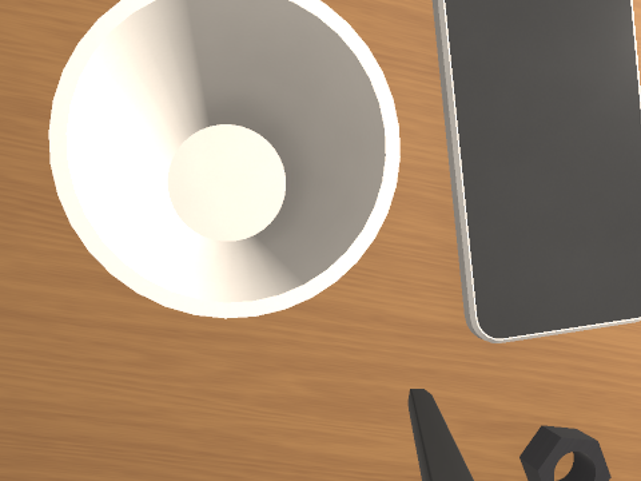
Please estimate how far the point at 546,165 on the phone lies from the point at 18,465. roughly 21 centimetres
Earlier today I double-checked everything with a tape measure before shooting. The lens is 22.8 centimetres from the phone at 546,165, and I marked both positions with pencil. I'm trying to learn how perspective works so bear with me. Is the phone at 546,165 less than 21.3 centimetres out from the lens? no
